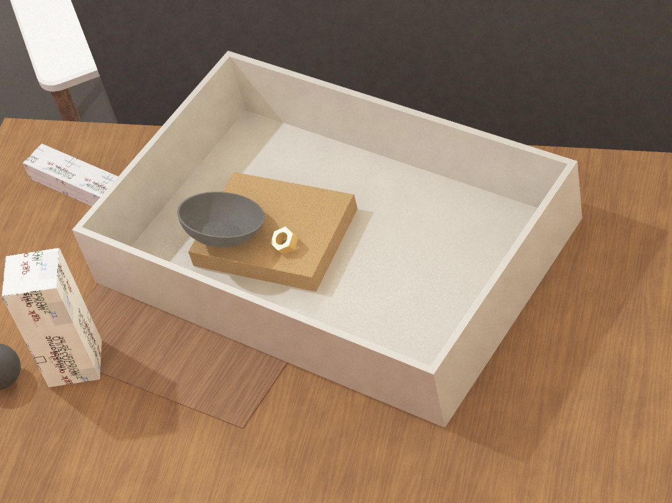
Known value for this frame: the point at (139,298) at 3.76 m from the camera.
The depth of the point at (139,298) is 3.76 m.
